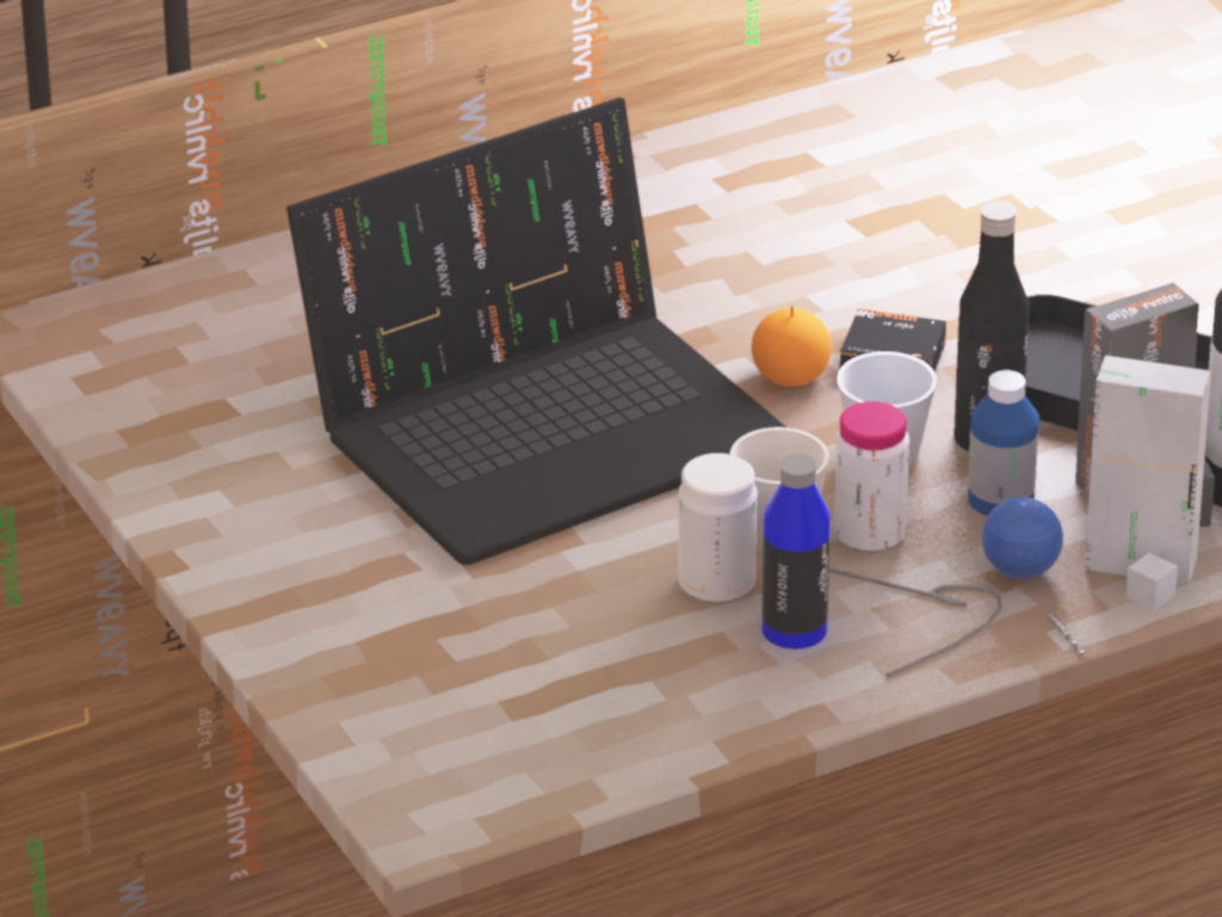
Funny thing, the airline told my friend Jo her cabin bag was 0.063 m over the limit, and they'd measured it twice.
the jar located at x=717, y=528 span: 0.12 m
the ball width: 0.07 m
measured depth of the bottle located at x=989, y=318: 4.26 m
